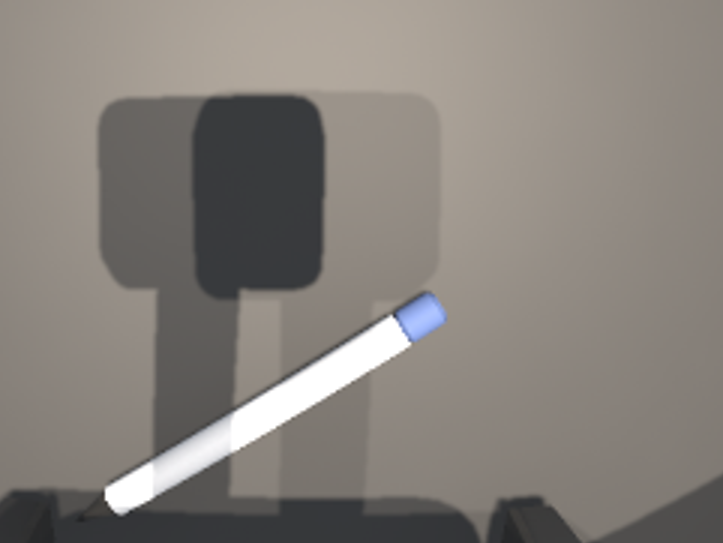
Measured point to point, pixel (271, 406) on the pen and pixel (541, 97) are 8.1 centimeters apart.
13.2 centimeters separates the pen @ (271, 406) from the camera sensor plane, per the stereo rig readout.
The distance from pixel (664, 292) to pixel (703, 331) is 1.6 centimeters.
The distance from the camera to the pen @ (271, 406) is 13.2 centimeters.
